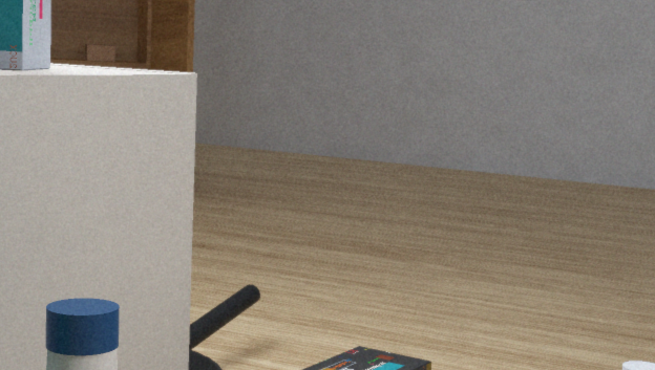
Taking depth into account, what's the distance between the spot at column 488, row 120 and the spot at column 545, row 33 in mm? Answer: 298mm
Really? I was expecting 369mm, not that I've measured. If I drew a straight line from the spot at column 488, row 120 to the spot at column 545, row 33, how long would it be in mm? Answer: 298mm
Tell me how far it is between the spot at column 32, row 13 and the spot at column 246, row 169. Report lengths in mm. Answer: 2373mm
